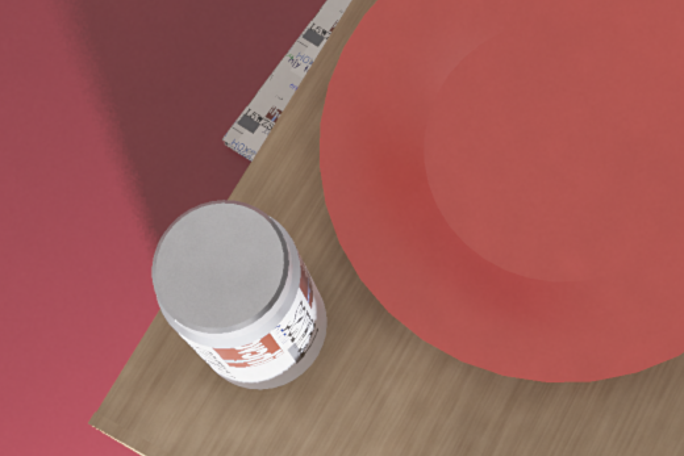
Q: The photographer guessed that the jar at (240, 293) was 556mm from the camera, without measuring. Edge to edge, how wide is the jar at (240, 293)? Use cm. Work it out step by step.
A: Depth ≈ 66.1 cm
Endpoints: (189, 343), (294, 244)
Apparent span = √((294 − 189)² + (343 − 244)²) = 144 px
Focal length ≈ 1570 px
Physical span = depth × apparent span ÷ focal length = 66.1 × 144 ÷ 1570 = 6.1 cm
